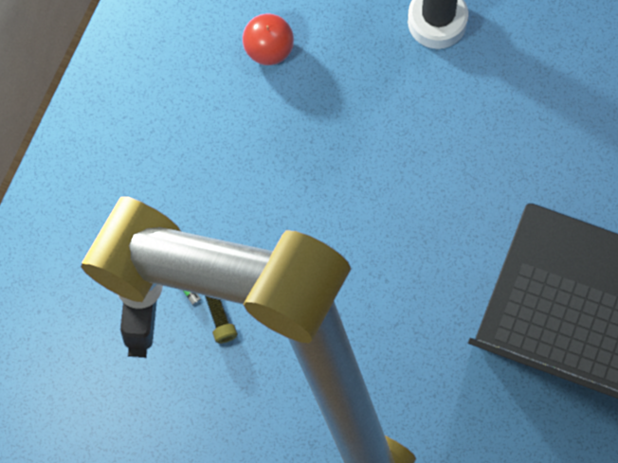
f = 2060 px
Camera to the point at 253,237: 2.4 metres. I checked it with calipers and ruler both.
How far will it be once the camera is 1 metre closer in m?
1.4 metres.
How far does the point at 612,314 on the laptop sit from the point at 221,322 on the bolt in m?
0.45 metres.
